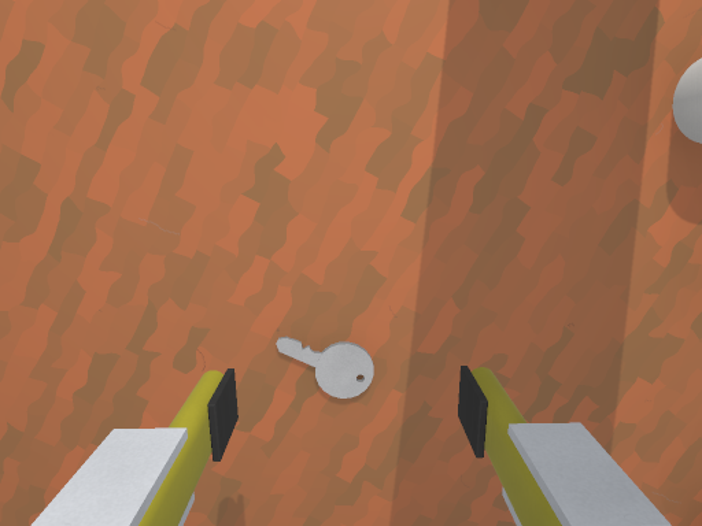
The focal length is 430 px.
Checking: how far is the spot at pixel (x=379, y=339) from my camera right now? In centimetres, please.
20.2 cm
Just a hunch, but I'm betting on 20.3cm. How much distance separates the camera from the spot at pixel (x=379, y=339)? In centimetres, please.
20.2 cm
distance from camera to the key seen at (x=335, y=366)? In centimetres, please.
20.1 cm
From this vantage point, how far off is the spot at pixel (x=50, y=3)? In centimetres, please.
16.8 cm
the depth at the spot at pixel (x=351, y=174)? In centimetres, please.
18.6 cm
